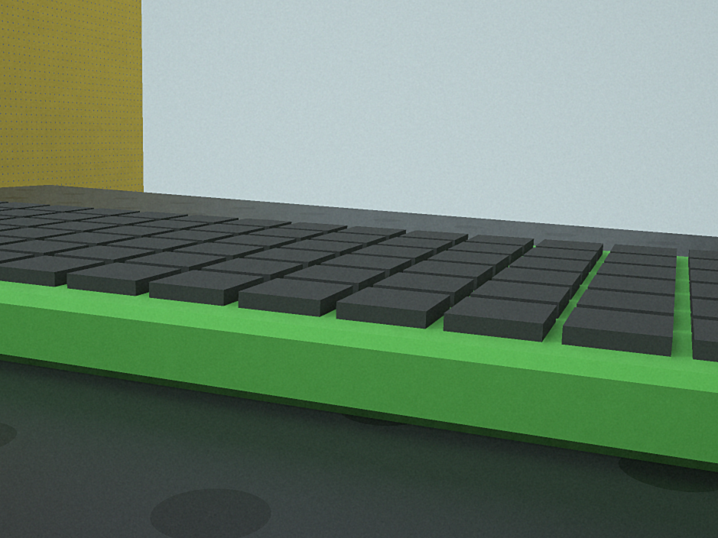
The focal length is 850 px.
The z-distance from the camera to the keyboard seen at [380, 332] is 14cm.
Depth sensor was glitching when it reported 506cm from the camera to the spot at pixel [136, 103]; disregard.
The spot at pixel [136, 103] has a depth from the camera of 479cm.
